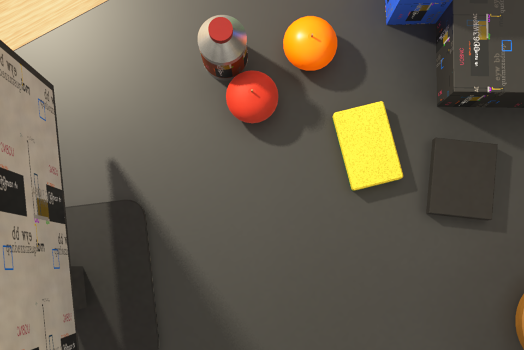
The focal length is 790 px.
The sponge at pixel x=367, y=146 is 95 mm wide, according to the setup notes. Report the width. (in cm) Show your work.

True size ≈ 9.5 cm (your figure)
So the width is 9.5 cm.
